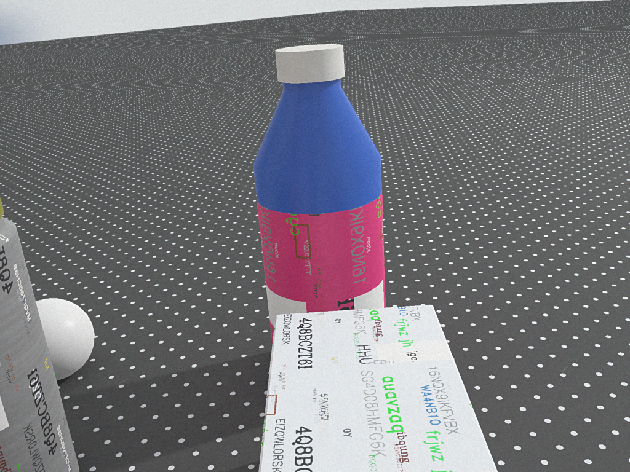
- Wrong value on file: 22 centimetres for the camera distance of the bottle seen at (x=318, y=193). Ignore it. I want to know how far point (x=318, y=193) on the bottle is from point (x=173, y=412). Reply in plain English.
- Going straight from point (x=318, y=193) on the bottle to point (x=173, y=412) covers 13.5 centimetres.
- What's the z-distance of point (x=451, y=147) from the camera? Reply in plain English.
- Measured from the camera, point (x=451, y=147) is 76.1 centimetres away.
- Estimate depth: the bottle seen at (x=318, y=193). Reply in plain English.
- The distance from the camera to the bottle seen at (x=318, y=193) is 26.7 centimetres.
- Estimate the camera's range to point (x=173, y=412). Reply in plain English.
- The z-distance from the camera to point (x=173, y=412) is 30.8 centimetres.
